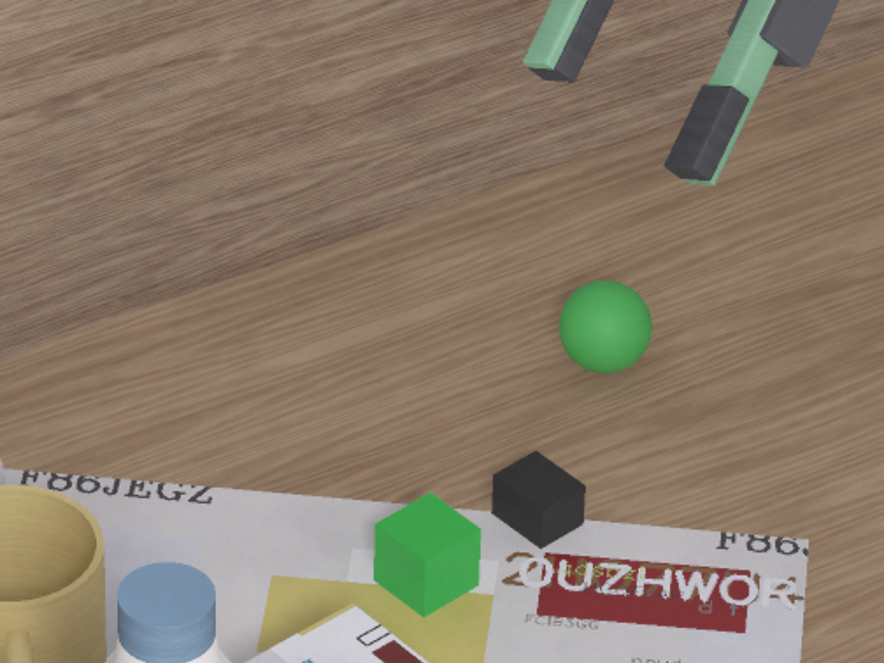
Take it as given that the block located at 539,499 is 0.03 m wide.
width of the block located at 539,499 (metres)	0.03
